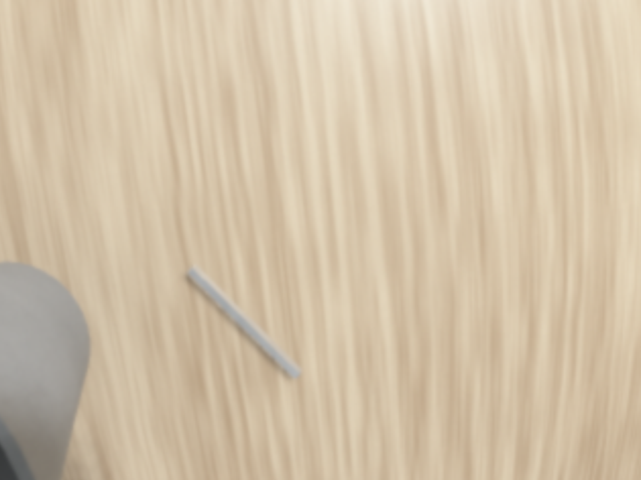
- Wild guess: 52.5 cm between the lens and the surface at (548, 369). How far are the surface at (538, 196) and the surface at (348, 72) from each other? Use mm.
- 68 mm
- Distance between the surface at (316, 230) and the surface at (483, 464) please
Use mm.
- 101 mm
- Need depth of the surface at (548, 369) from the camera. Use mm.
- 191 mm
